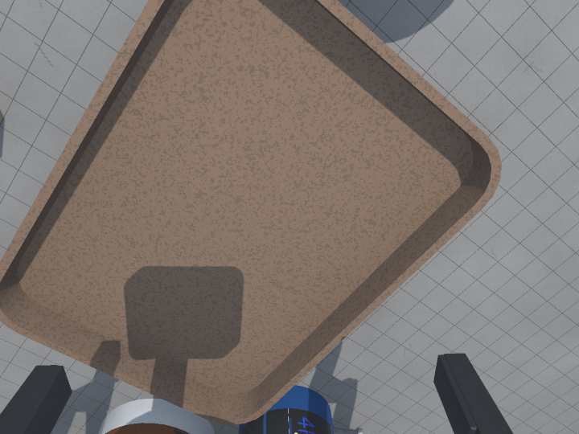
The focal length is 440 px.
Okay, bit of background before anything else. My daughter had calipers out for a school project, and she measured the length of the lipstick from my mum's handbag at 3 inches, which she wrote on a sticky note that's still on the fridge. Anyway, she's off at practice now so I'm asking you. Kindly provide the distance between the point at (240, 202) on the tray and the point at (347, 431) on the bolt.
about 6.1 inches
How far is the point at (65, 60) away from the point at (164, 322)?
about 4.7 inches
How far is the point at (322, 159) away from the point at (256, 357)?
about 4.3 inches
